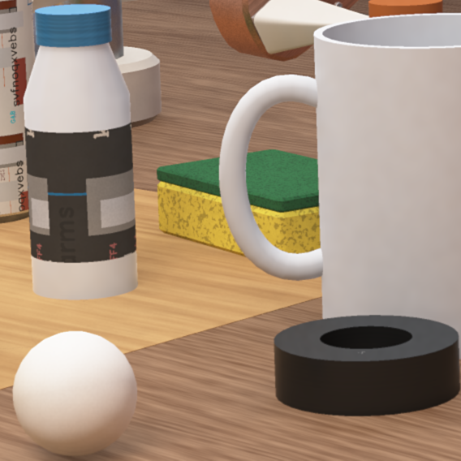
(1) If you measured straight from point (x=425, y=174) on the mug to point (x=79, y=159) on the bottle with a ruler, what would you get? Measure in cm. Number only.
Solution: 17.2
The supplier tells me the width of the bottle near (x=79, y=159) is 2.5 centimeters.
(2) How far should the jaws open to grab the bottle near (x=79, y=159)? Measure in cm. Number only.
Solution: 2.5
